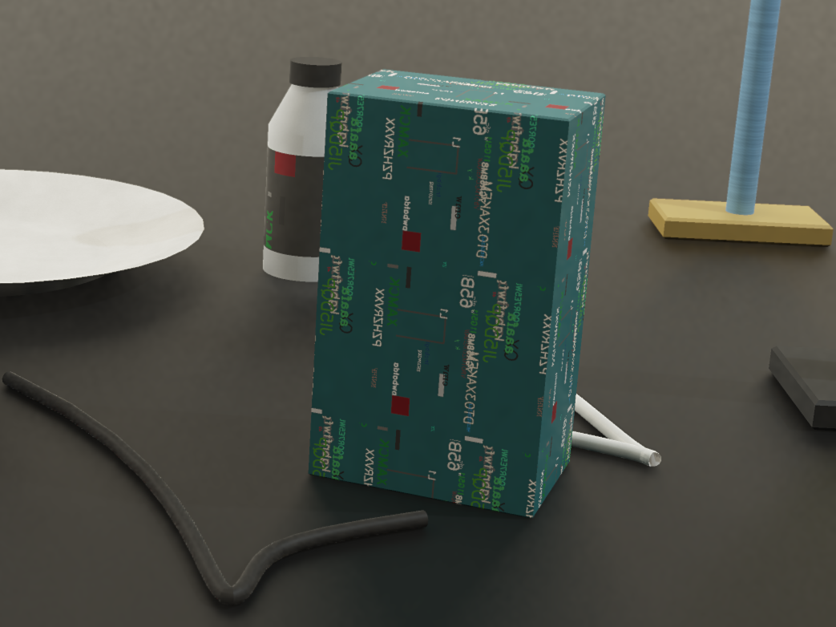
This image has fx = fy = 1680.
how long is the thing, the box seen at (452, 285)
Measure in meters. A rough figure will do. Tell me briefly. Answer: Somewhere around 0.17 m.
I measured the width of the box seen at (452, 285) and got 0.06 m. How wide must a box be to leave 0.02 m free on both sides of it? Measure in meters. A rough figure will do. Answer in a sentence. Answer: Going by the figure you gave, it's 0.1 m.
